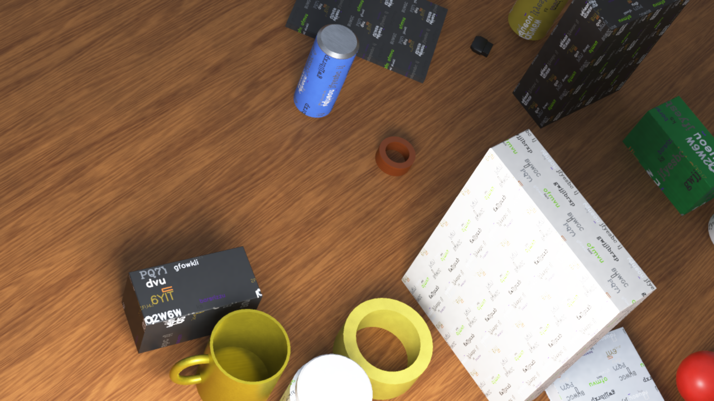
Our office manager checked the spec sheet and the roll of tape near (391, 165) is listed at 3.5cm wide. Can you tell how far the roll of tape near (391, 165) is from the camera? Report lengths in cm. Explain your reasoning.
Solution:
Real span = 3.5 cm (your figure)
Opposite edges: (378, 147), (411, 164)
Apparent span = sqrt((411 - 378)^2 + (164 - 147)^2) = 37 px
Focal length: about 1150 px
Distance from the camera = focal length * real span / apparent span = 1150 * 3.5 / 37 = 108.8 cm
